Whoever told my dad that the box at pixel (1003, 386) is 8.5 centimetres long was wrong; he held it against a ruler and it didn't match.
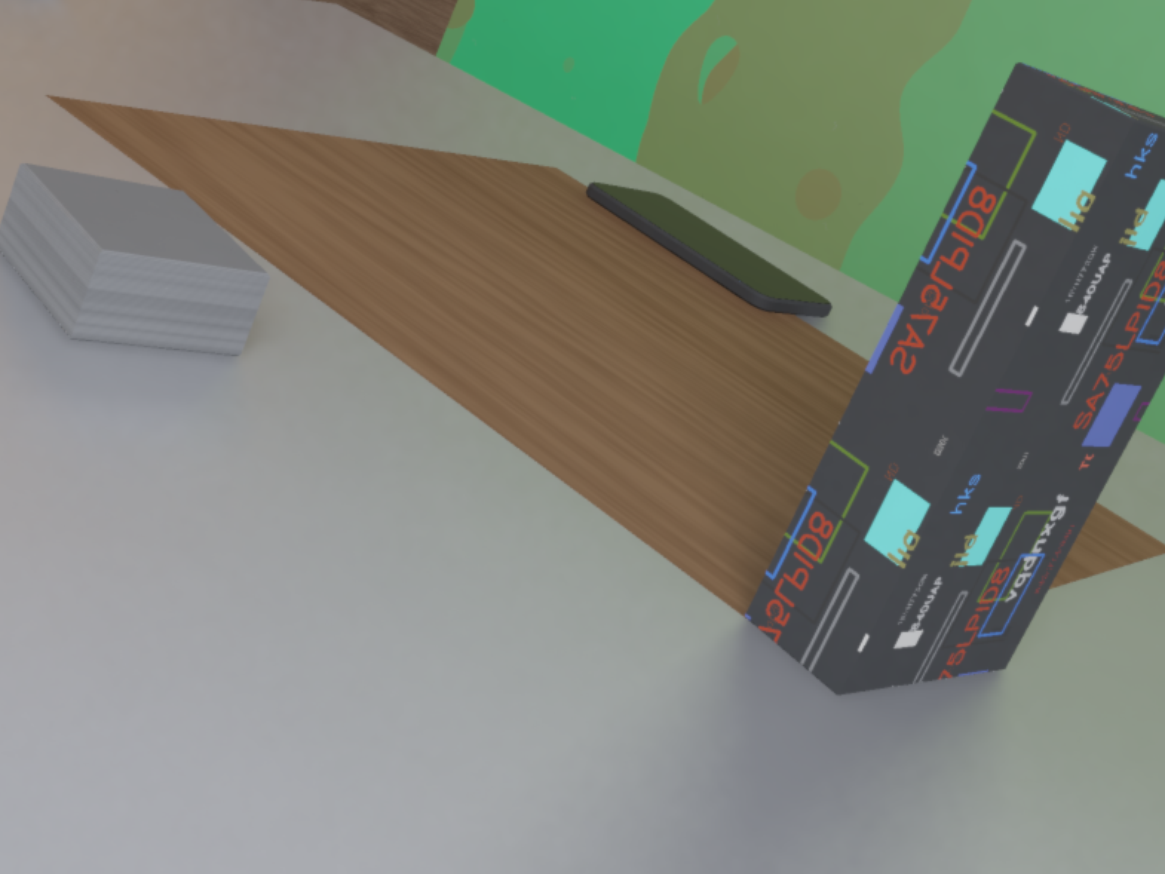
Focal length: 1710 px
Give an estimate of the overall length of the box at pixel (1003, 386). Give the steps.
Depth ≈ 49.0 cm
Edge pixels: (864, 690), (1148, 111)
Size in pixels = √((1148 - 864)² + (690 - 111)²) = 645 px
Real size = depth × size in pixels / focal length = 49.0 × 645 / 1710 = 18.5 cm
